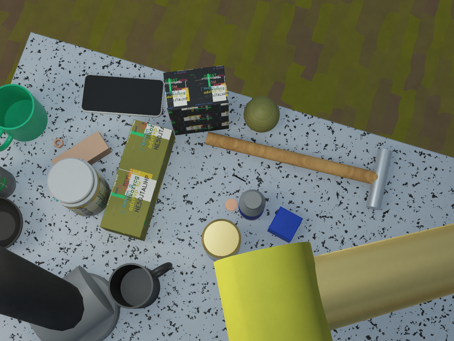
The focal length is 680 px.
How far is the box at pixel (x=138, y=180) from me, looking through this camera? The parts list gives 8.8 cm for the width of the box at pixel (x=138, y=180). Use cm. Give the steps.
Actual size ≈ 8.8 cm (from the question)
Endpoints: (116, 173), (160, 186)
Size in pixels = √((160 − 116)² + (186 − 173)²) = 46 px
Depth = focal length × actual size / size in pixels = 680 × 8.8 / 46 = 130.1 cm
